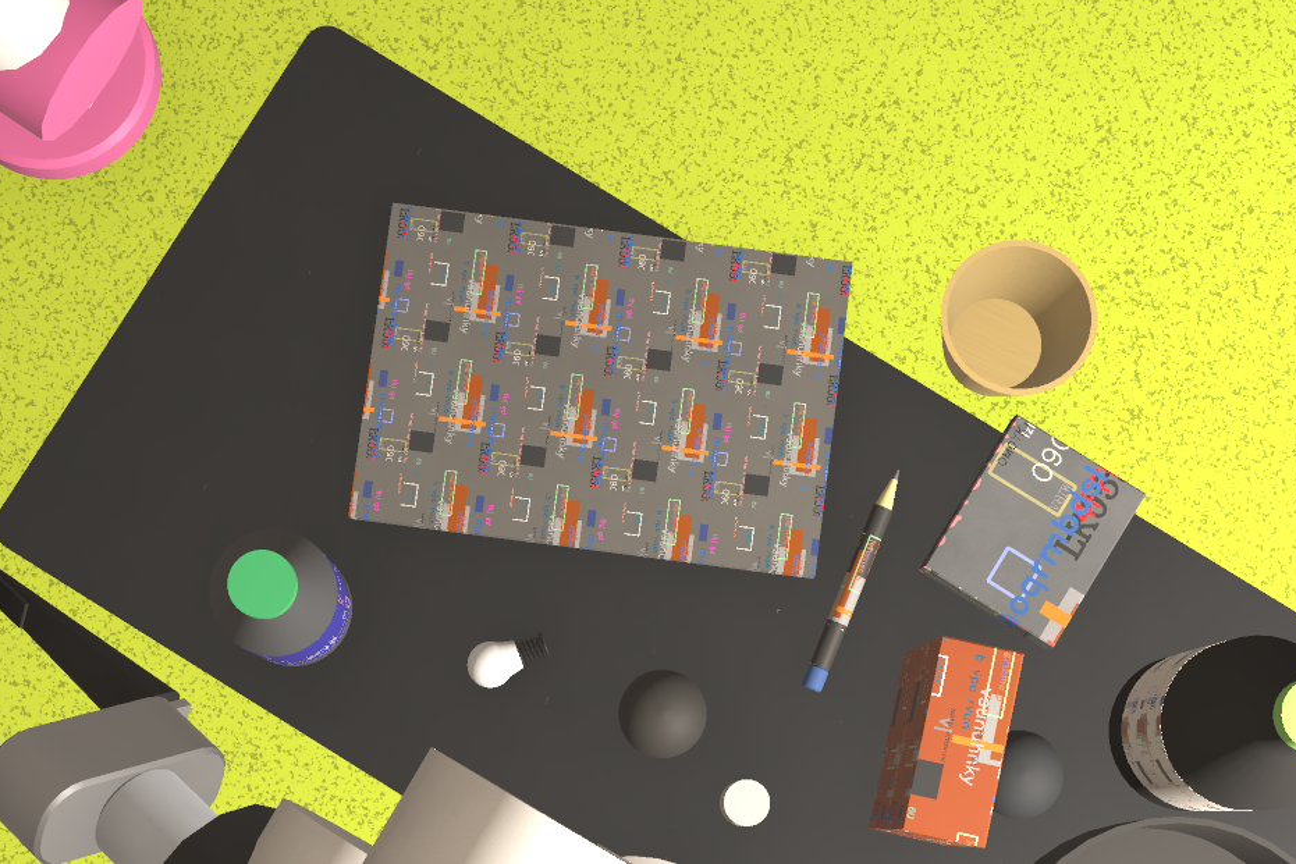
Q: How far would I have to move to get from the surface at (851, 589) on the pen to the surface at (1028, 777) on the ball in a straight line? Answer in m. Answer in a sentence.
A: From the surface at (851, 589) on the pen to the surface at (1028, 777) on the ball it is 0.13 m.
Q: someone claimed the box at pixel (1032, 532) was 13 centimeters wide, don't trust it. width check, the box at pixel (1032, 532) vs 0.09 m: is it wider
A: Nope
